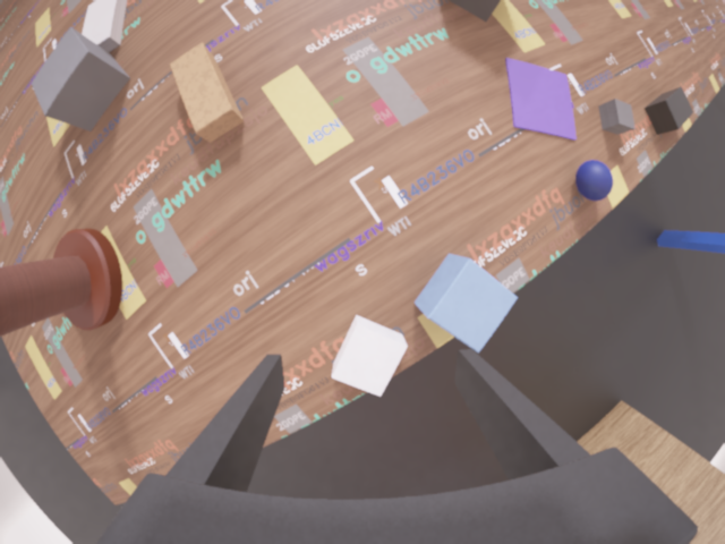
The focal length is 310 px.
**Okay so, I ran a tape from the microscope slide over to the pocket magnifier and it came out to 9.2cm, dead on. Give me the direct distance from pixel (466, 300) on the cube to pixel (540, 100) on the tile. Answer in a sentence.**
The distance is about 18.1cm.

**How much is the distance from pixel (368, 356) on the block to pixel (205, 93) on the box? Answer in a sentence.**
I get 21.2cm.

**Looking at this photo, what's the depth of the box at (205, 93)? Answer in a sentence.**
I'd say 17.1cm.

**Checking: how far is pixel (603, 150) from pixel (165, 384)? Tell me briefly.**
Approximately 44.3cm.

